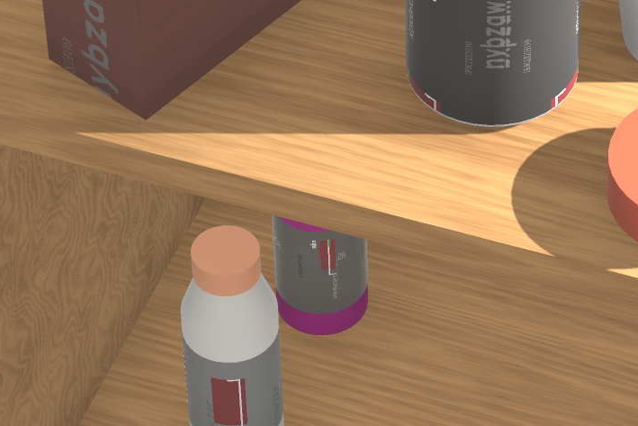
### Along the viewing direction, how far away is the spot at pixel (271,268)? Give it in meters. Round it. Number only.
1.7

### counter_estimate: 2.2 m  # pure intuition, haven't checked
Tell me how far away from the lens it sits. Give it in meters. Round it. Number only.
1.7

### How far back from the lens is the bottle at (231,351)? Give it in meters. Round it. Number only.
1.5

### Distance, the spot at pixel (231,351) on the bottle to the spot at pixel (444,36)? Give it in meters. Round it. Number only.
0.3

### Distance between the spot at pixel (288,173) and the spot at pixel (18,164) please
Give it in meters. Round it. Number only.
0.2

